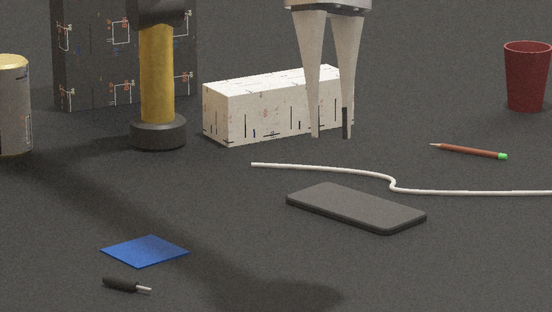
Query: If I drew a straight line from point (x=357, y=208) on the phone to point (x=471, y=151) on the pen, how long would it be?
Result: roughly 27 cm
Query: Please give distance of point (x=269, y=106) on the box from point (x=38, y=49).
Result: roughly 61 cm
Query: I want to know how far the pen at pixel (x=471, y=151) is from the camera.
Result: roughly 199 cm
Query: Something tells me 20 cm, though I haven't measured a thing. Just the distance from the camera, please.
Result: roughly 199 cm
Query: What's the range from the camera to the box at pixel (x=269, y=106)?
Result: roughly 204 cm
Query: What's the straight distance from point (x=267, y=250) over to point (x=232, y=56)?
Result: roughly 83 cm
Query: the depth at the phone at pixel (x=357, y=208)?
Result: roughly 178 cm
